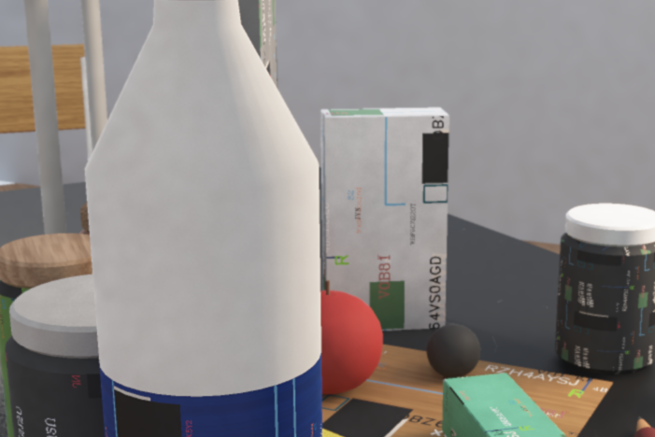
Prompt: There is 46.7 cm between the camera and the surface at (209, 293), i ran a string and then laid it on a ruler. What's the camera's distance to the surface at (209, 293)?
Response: Measured from the camera, the surface at (209, 293) is 46.7 cm away.

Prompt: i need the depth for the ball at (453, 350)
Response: Relative to the camera, the ball at (453, 350) sits at a depth of 92 cm.

